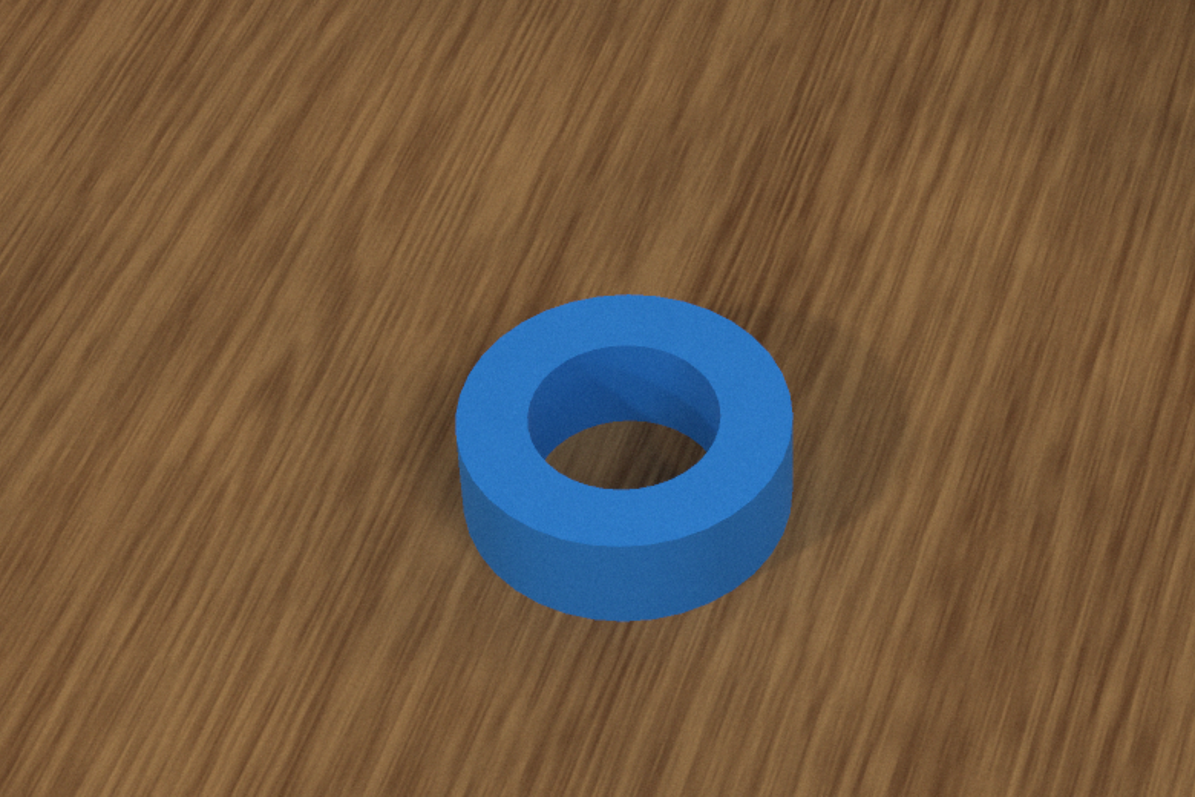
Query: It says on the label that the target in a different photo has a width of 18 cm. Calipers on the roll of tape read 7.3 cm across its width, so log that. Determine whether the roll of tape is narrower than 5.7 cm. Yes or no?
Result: no
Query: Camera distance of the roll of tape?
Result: 71.5 cm
